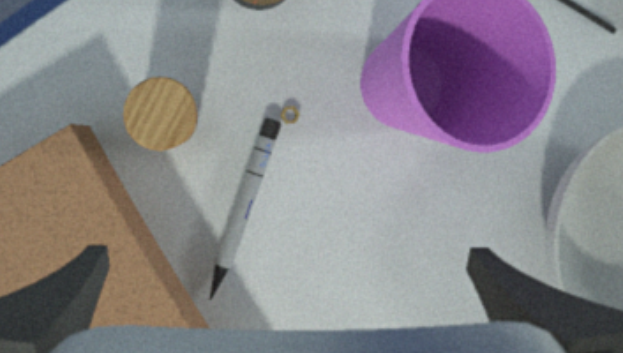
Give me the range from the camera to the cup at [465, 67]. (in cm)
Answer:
32 centimeters
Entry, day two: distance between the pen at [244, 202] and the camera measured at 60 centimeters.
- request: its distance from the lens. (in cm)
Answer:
60 centimeters
